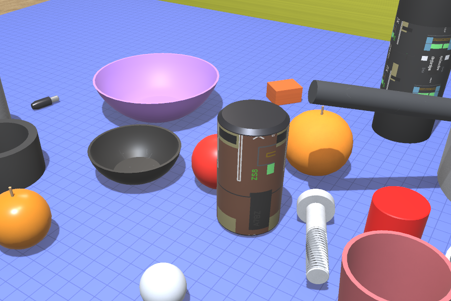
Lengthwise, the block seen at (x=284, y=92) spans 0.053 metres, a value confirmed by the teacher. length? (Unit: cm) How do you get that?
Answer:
Real size = 5.3 cm, as given
There's nothing to calculate: the length is 5.3 cm.
